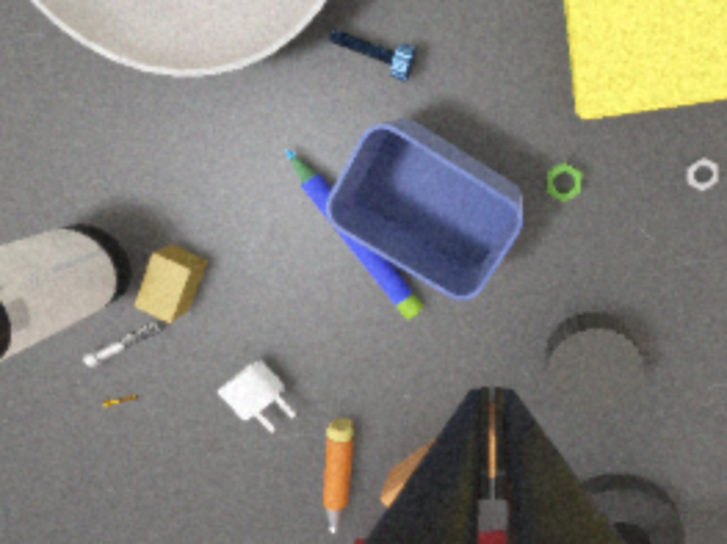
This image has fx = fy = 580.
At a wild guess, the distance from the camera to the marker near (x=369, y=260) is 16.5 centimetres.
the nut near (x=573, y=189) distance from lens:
31.1 centimetres
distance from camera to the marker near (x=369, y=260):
35.4 centimetres
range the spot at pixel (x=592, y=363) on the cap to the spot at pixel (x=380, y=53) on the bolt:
21.4 centimetres
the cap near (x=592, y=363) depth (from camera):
32.2 centimetres
